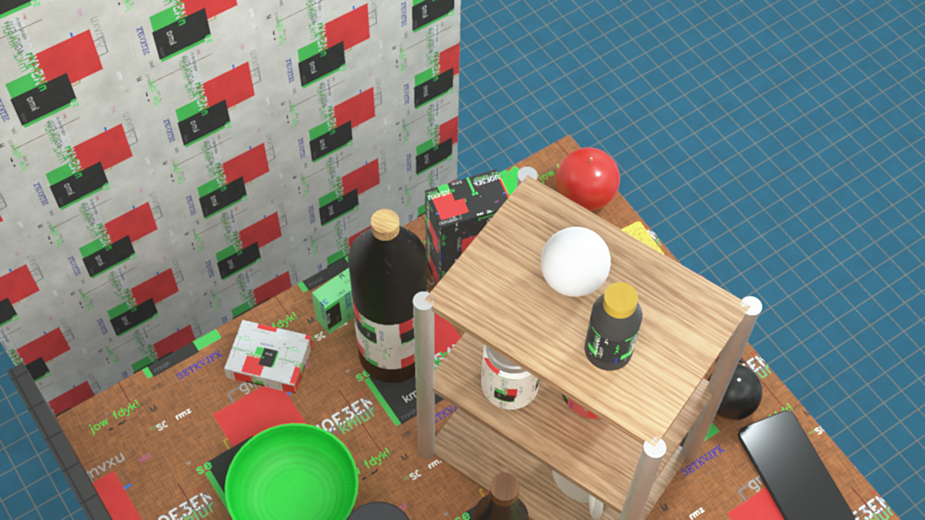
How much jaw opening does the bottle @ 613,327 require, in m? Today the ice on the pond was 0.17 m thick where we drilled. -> 0.04
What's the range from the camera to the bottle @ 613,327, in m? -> 1.21
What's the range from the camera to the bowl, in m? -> 1.62
